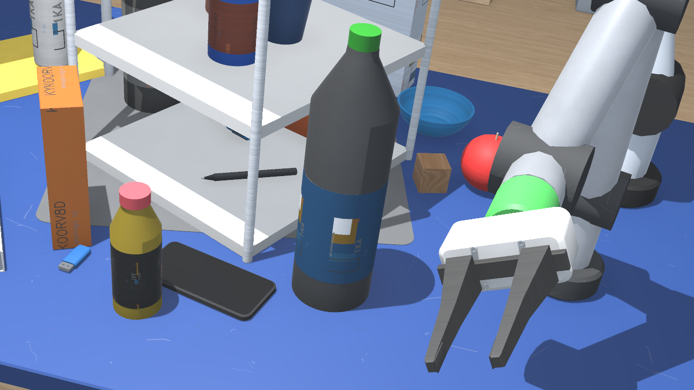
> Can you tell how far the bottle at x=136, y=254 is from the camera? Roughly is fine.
86 centimetres
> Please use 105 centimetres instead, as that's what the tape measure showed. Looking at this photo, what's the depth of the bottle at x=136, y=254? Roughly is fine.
105 centimetres
